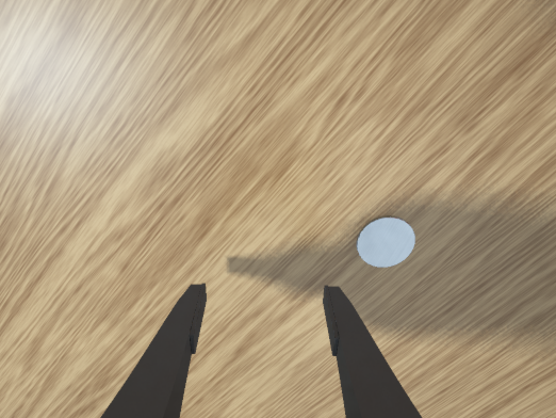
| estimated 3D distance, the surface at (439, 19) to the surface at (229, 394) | 19cm |
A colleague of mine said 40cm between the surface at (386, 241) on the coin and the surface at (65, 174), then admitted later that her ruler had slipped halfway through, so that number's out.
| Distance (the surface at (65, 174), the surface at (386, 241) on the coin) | 13cm |
